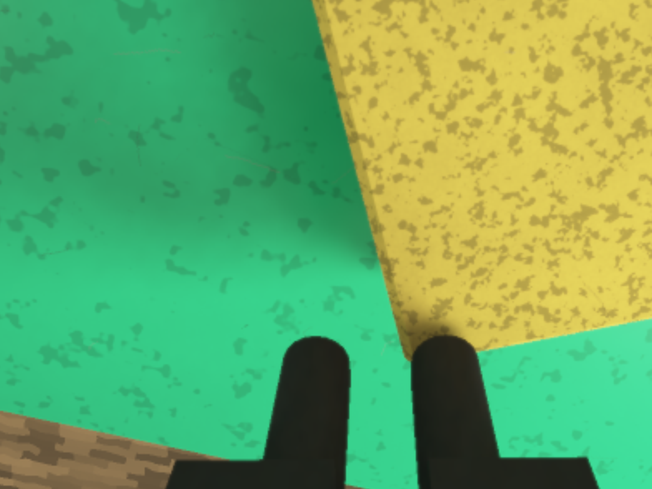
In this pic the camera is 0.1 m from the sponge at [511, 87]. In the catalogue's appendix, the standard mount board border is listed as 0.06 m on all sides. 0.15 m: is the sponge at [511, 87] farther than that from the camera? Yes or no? no
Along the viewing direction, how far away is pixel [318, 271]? 0.15 m
